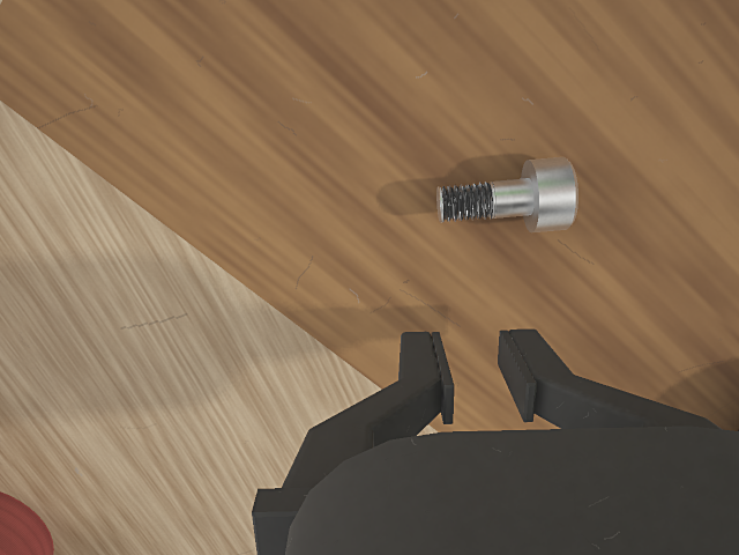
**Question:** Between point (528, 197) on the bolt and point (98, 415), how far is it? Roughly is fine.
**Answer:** ~15 cm

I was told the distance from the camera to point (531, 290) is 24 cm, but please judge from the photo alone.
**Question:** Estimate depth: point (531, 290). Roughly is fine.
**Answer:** It's roughly 16 cm from the lens.

